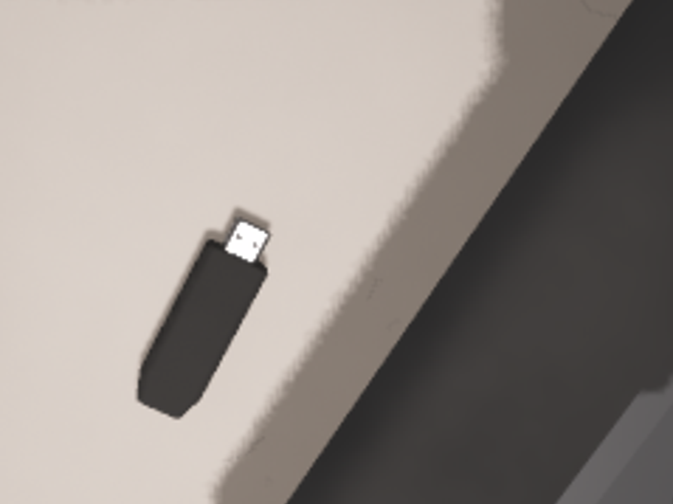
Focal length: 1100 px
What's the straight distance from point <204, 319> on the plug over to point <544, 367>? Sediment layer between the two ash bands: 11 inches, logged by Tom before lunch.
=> 3 inches
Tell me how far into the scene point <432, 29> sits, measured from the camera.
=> 8.7 inches
